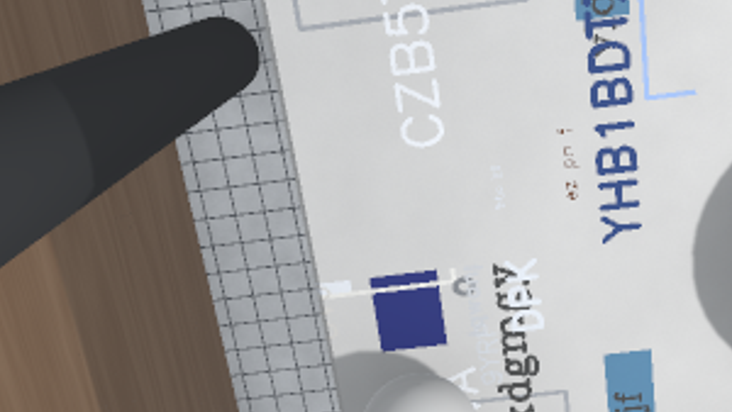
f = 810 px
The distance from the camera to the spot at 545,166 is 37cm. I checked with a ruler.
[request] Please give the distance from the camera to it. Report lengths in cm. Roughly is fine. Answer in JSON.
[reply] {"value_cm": 37}
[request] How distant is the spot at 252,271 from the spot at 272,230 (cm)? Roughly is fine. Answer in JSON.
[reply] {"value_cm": 8}
